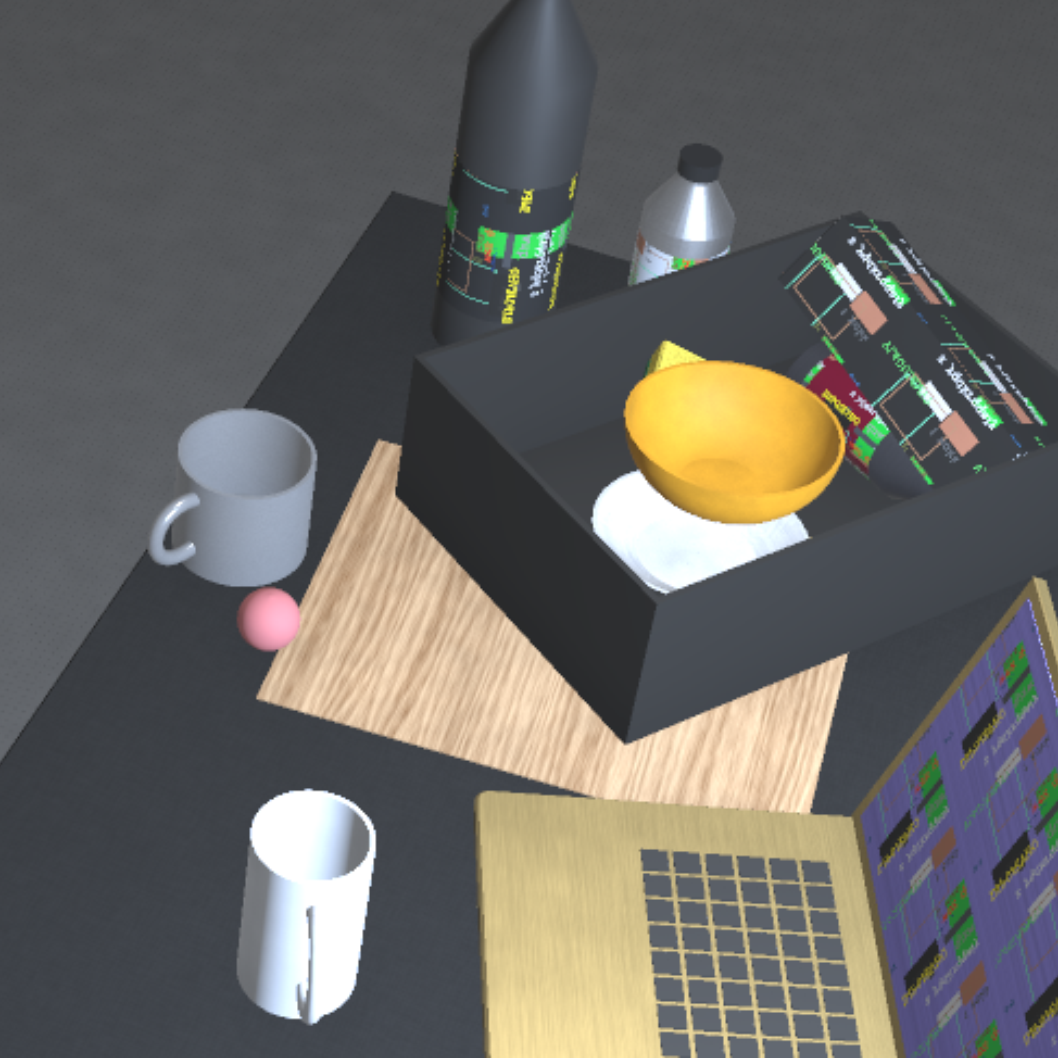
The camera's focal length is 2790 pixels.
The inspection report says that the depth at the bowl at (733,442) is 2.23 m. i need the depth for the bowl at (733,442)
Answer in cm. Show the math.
Distance from the camera ≈ 223.0 cm (your figure)
There's nothing to calculate: the depth is 223.0 cm.
